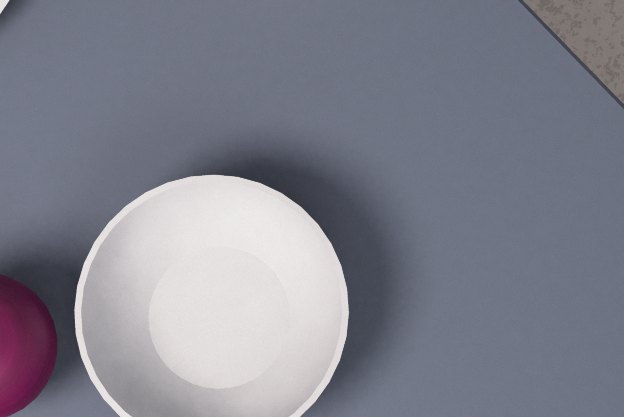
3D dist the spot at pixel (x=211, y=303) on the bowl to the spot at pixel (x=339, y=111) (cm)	10.8
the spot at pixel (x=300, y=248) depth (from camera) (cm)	93.9
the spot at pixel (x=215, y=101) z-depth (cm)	96.8
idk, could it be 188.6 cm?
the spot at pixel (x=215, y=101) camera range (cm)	96.8
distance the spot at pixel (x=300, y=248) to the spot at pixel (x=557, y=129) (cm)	13.3
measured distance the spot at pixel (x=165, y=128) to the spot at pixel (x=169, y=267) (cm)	6.6
